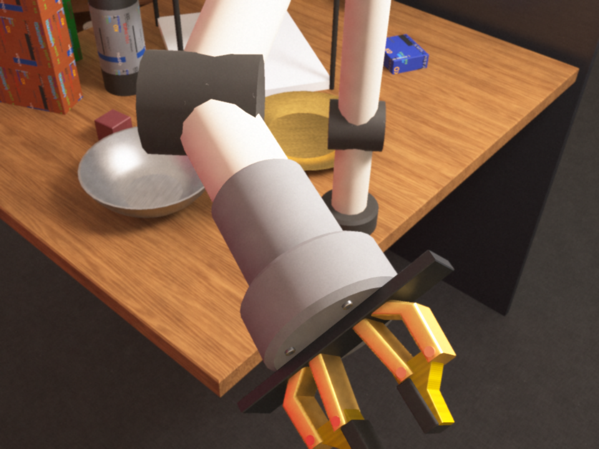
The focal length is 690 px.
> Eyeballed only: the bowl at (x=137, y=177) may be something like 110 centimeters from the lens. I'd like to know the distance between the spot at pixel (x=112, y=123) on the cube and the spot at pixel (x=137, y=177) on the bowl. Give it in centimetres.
10.2 centimeters
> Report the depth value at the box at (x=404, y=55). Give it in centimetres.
120.9 centimeters
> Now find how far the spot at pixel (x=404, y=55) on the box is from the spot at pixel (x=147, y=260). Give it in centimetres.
61.1 centimeters
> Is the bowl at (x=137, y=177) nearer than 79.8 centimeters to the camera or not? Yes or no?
no
